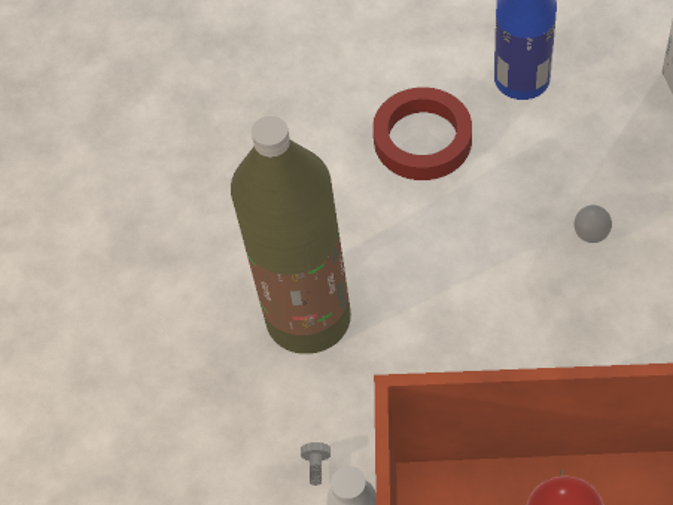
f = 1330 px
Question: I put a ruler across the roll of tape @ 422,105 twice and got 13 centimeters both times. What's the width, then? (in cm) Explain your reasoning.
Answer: Real size ~ 13.0 cm (given)
So the width is 13.0 cm.
